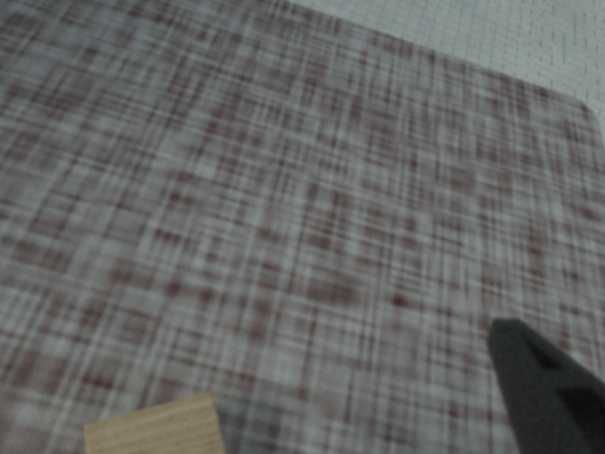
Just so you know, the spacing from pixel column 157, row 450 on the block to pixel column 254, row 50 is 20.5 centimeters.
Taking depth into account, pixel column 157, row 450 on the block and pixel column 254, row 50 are 20.5 centimeters apart.
